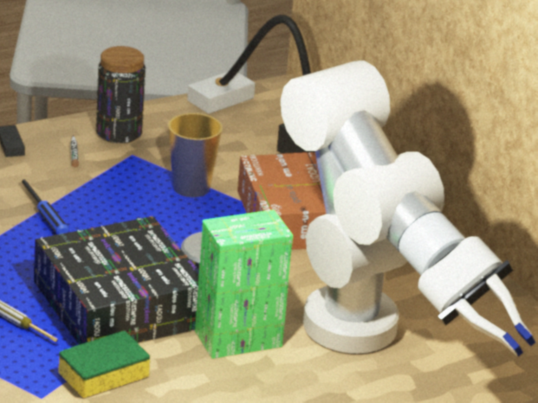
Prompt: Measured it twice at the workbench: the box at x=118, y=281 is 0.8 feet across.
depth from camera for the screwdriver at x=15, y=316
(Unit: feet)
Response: The camera is 10.8 feet from the screwdriver at x=15, y=316.

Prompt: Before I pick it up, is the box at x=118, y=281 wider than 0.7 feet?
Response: Yes.

